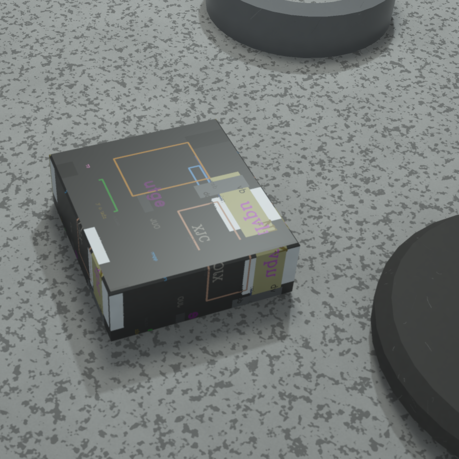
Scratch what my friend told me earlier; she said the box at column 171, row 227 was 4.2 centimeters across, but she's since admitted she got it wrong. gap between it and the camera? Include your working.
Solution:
True span ≈ 7.7 cm
Edges: (73, 249), (267, 196)
Span in the image = sqrt((267 - 73)^2 + (249 - 196)^2) = 201 px
Focal length ≈ 880 px
Distance = focal length * true span / span in the image = 880 * 7.7 / 201 = 33.7 cm
